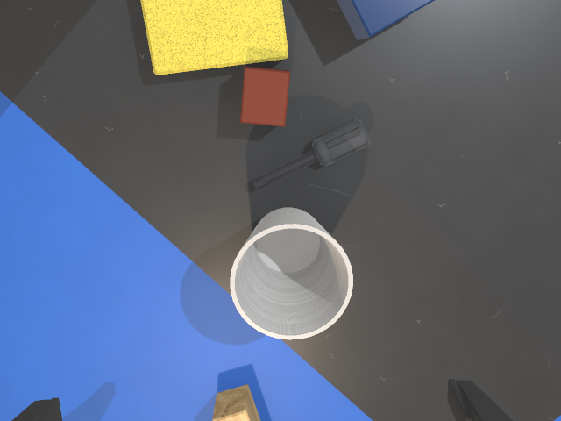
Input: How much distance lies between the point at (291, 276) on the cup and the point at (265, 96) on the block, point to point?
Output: Looks like 14.5 centimeters.
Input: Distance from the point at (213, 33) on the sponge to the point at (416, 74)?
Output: My estimate is 15.1 centimeters.
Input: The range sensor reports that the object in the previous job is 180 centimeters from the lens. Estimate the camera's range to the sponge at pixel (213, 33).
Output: It's roughly 40.4 centimeters from the lens.
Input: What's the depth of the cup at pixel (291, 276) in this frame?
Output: I'd say 46.6 centimeters.
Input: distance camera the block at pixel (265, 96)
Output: 40 centimeters or so.
